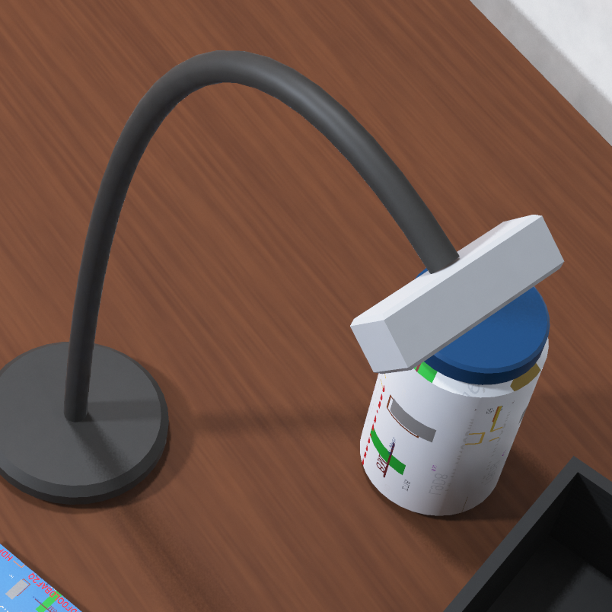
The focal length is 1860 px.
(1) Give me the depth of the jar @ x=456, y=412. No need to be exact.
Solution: approximately 104 centimetres
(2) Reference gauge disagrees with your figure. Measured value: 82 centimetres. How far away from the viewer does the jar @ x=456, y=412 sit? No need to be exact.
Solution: 82 centimetres
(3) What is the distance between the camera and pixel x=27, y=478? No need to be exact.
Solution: approximately 86 centimetres
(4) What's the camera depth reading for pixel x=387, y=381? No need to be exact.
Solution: approximately 84 centimetres
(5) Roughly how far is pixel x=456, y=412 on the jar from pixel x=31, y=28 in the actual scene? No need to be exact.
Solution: approximately 38 centimetres
